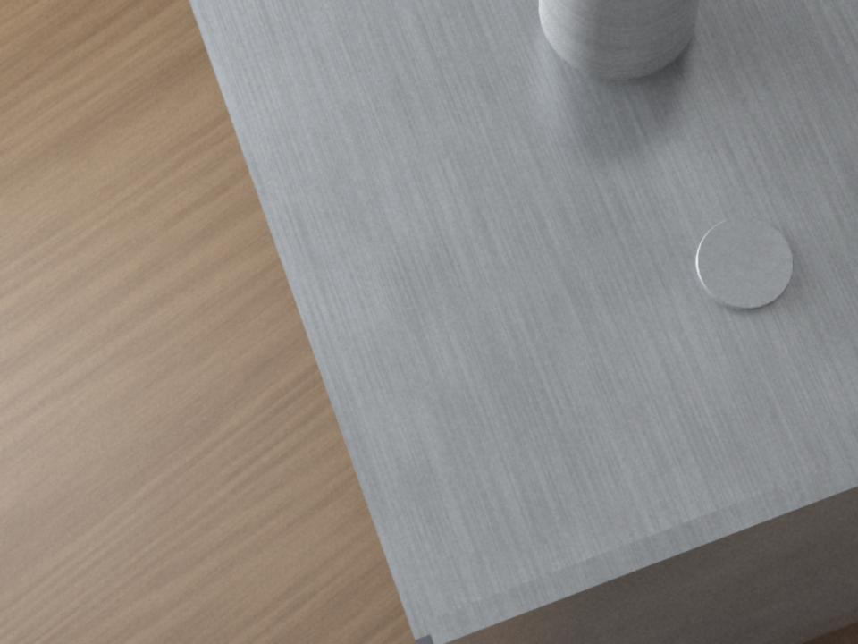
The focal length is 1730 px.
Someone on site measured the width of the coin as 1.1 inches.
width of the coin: 1.1 inches.
